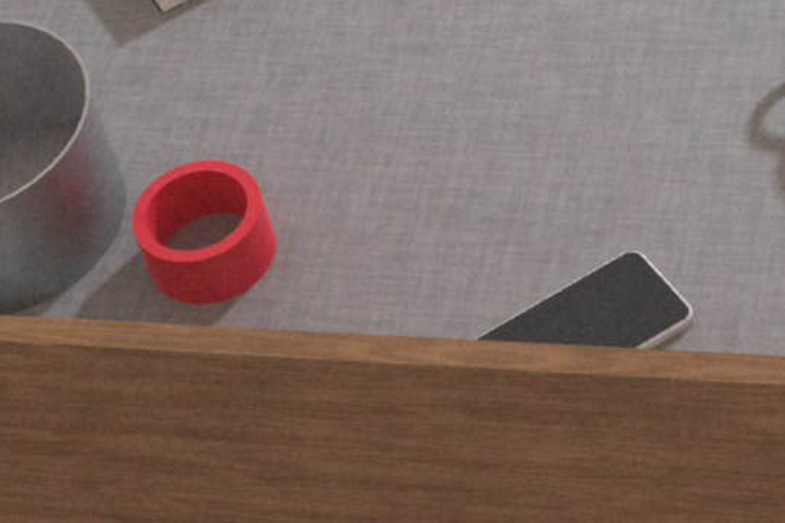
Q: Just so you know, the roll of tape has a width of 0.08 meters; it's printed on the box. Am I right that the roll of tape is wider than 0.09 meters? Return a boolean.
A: False
